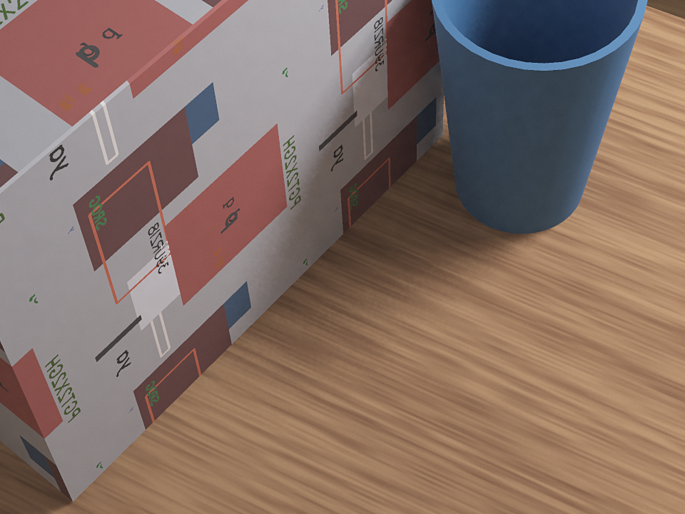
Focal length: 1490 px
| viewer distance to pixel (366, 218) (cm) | 56 |
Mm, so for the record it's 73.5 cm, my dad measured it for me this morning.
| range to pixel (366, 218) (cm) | 73.5 |
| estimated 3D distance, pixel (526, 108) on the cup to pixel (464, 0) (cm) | 7.2 |
